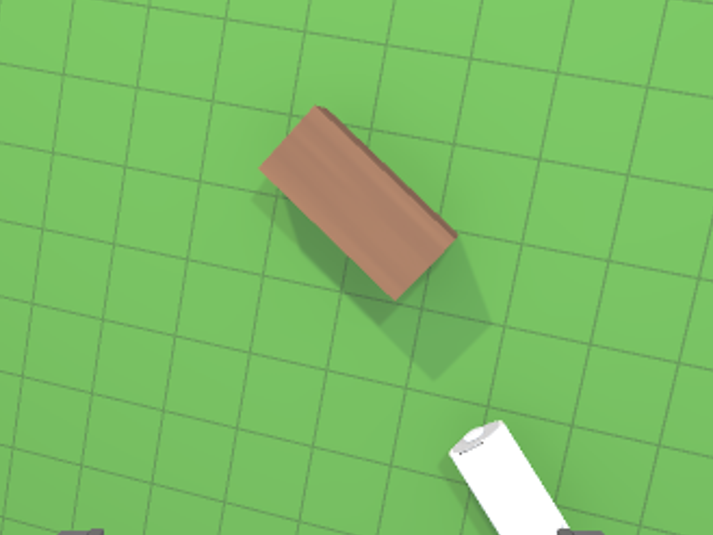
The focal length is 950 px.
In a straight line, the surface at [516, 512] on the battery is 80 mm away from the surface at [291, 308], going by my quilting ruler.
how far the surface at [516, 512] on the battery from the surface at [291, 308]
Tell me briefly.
Straight line: 80 mm.
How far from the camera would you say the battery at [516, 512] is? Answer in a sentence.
It's 242 mm away.
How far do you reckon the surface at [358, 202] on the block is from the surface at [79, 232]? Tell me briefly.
Straight line: 86 mm.
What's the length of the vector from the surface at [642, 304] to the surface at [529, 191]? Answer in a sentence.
It comes to 41 mm.
